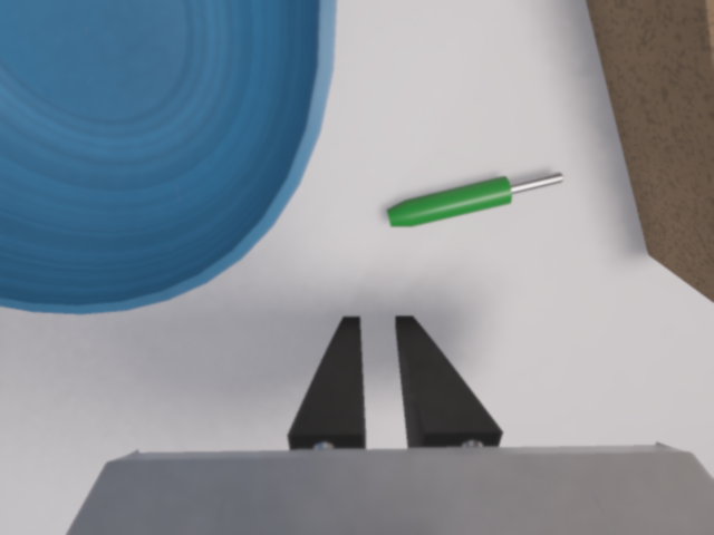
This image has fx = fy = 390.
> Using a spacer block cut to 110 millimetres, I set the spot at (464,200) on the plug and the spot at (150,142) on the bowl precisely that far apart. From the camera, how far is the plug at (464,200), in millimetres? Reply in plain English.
The camera is 139 millimetres from the plug at (464,200).
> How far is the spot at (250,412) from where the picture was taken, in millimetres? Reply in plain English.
That's 210 millimetres.
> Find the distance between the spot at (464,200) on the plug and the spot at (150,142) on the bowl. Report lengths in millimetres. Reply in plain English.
The answer is 110 millimetres.
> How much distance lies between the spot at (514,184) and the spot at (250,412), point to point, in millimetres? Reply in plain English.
It comes to 173 millimetres.
